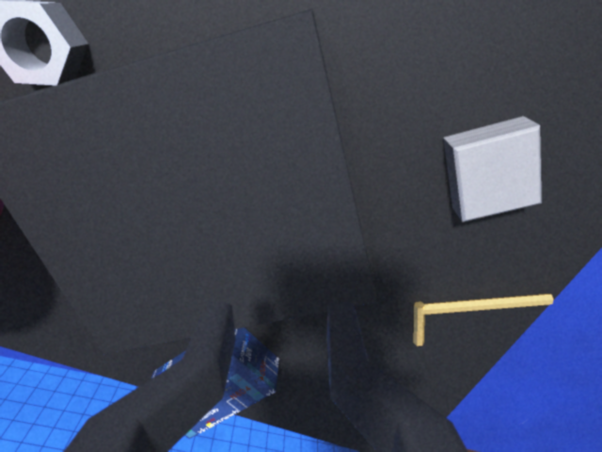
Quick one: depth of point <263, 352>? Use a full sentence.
The depth of point <263, 352> is 272 millimetres.
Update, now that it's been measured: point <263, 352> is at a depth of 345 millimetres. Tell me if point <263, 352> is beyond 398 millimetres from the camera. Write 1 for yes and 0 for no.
0
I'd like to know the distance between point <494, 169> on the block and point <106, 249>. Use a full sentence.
Between point <494, 169> on the block and point <106, 249>, the distance is 245 millimetres.
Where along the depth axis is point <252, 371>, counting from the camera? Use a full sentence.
The distance from the camera to point <252, 371> is 318 millimetres.
